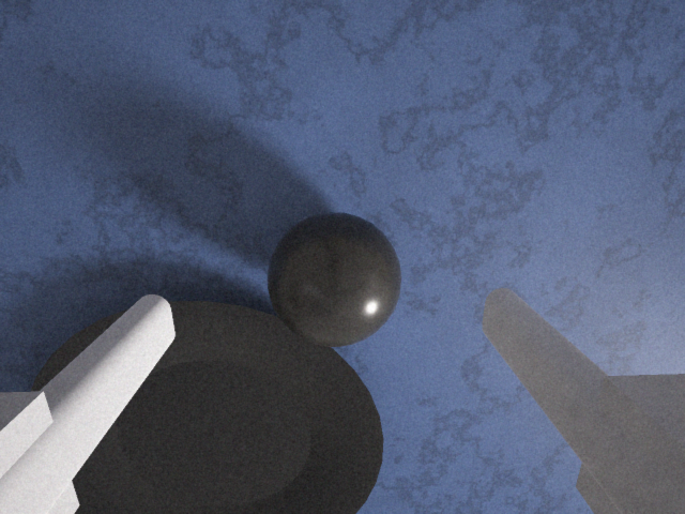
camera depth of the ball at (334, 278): 16 cm
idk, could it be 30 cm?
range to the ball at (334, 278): 16 cm
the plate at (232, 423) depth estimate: 26 cm
